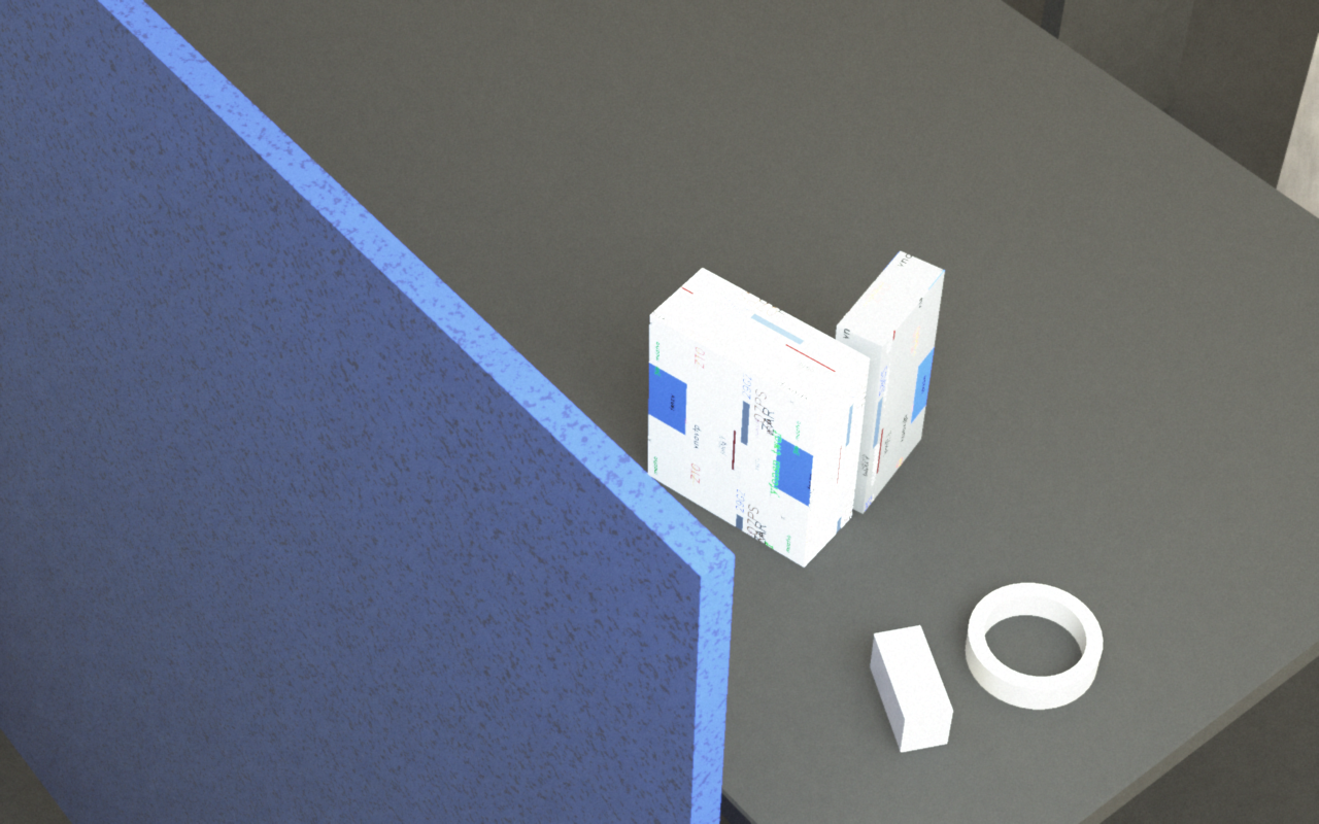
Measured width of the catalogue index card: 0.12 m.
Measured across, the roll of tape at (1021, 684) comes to 0.1 m.
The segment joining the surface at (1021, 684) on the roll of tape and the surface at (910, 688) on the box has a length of 0.09 m.
